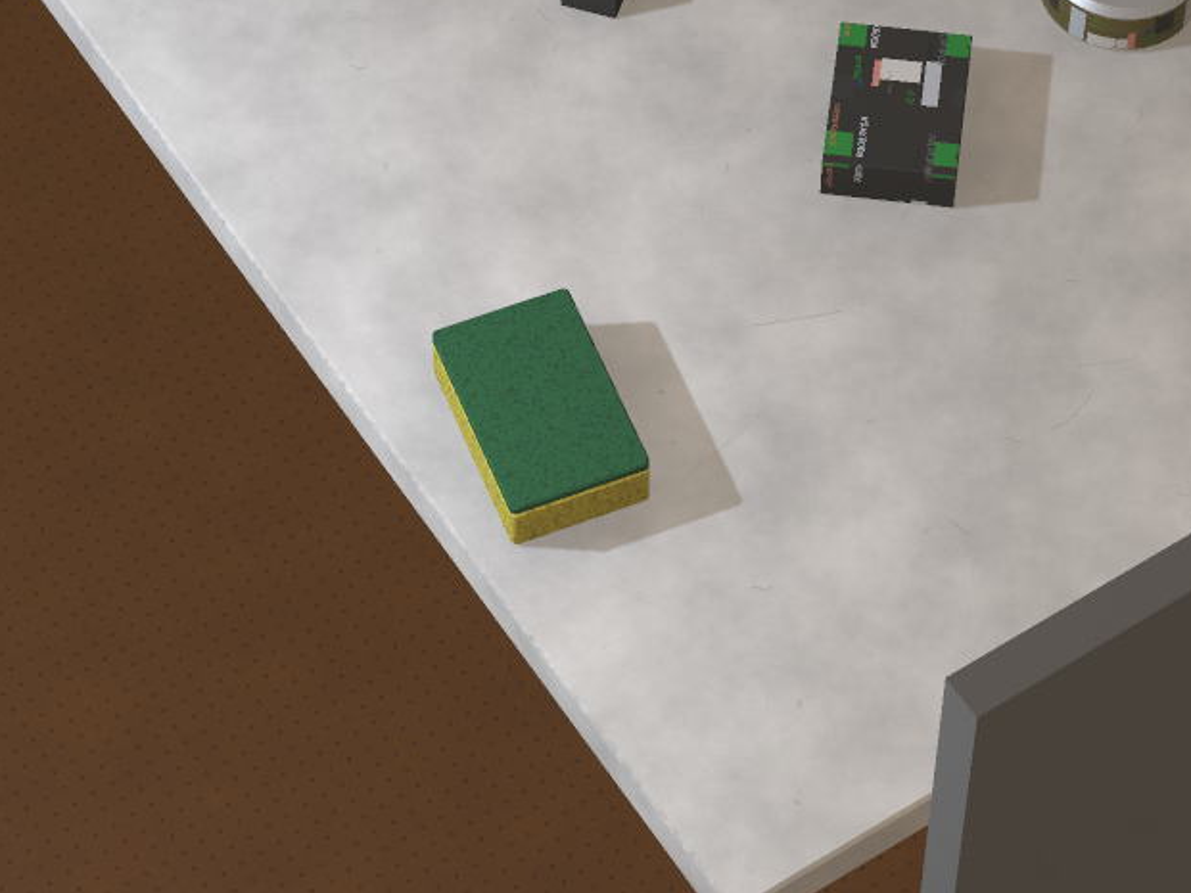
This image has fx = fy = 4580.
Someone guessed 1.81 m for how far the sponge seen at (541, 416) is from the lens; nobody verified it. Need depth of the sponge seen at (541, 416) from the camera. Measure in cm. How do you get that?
Real size: about 11.7 cm
Opposite edges: (494, 310), (588, 518)
Apparent size = sqrt((588 - 494)^2 + (518 - 310)^2) = 228 px
Depth = focal length * real size / apparent size = 4580 * 11.7 / 228 = 235.0 cm
